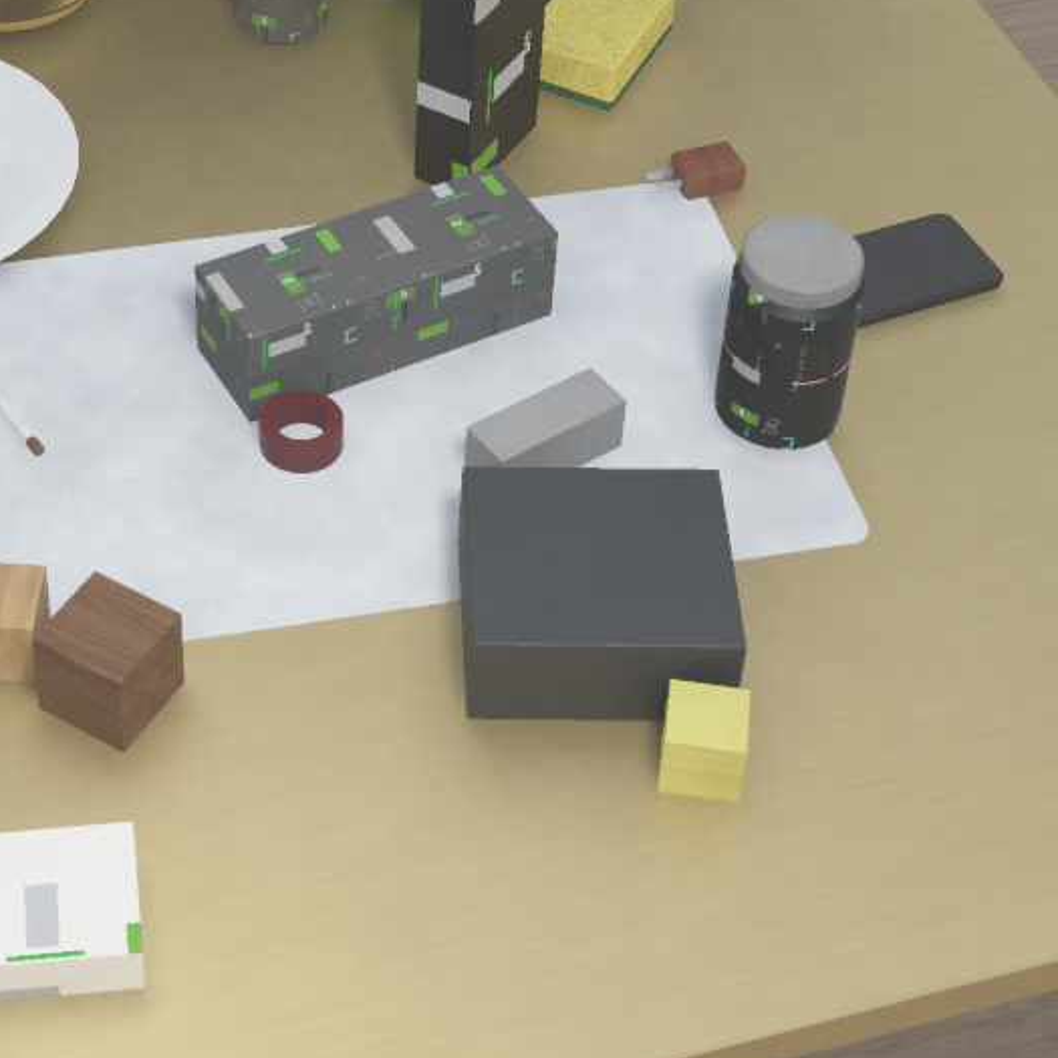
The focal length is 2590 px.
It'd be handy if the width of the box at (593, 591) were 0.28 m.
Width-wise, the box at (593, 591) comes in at 0.14 m.
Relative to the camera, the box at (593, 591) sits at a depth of 1.32 m.
